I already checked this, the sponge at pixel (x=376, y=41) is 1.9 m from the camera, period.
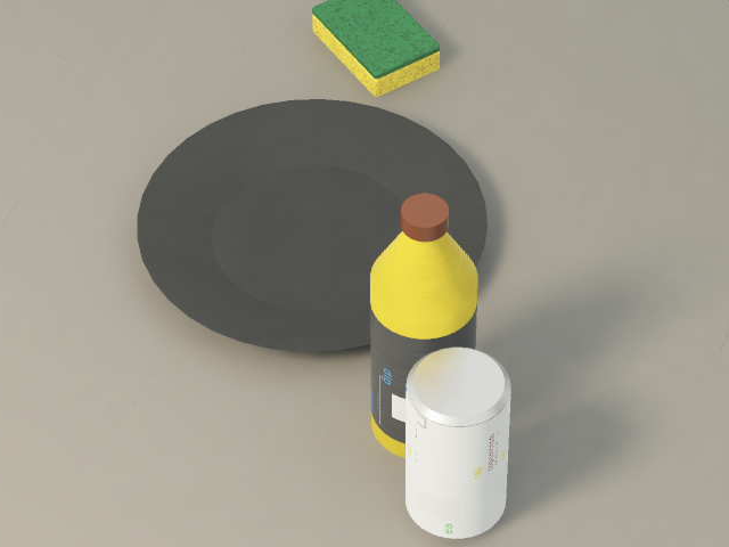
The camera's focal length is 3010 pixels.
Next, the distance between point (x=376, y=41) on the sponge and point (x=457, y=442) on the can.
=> 0.39 m
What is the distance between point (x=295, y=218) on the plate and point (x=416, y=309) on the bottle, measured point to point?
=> 0.23 m
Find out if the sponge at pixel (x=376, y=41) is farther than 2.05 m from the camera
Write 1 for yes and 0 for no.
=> 0
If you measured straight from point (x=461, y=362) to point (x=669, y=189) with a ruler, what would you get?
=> 0.29 m
